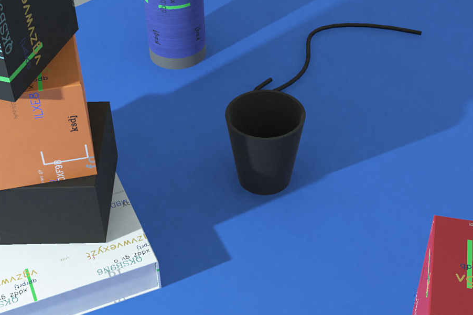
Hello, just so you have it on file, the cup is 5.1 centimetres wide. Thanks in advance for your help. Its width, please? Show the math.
True size ≈ 5.1 cm (from the question)
Answer: 5.1 cm
